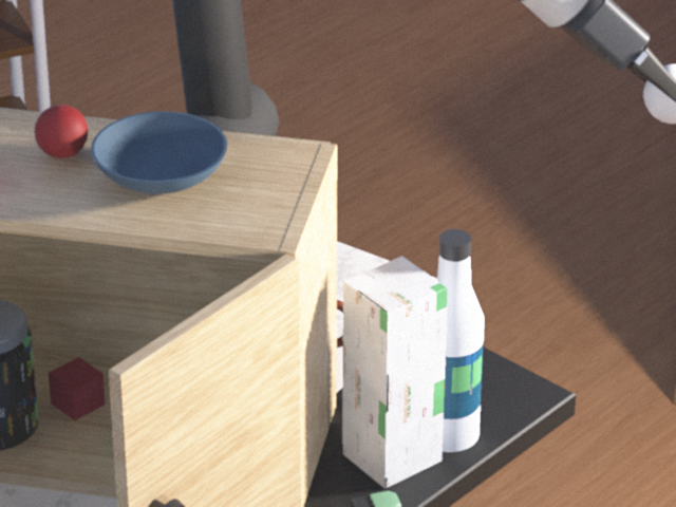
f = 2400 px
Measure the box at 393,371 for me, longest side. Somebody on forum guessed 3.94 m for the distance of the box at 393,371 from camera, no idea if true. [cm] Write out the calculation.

Depth ≈ 227.5 cm
Edge pixels: (393, 484), (395, 259)
Apparent size = √((395 − 393)² + (484 − 259)²) = 225 px
Real size = depth × apparent size / focal length = 227.5 × 225 / 2400 = 21.3 cm
